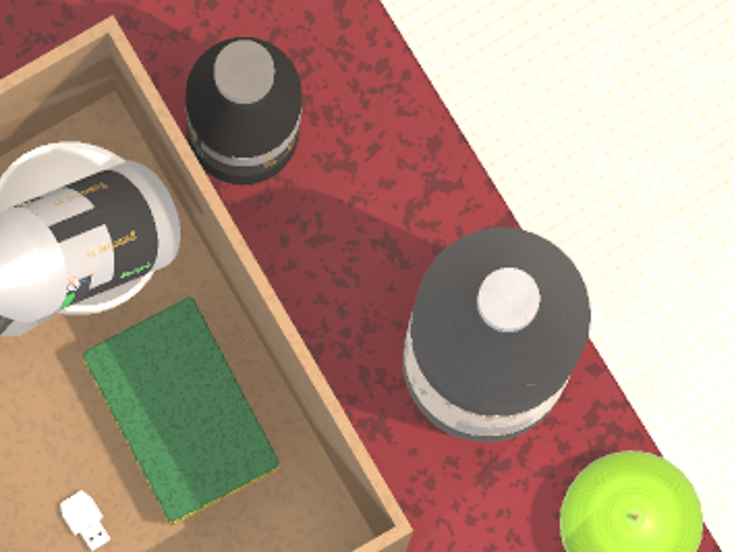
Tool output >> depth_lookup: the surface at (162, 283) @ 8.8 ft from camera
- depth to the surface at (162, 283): 8.8 ft
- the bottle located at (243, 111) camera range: 8.4 ft
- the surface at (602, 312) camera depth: 10.5 ft
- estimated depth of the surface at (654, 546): 8.6 ft
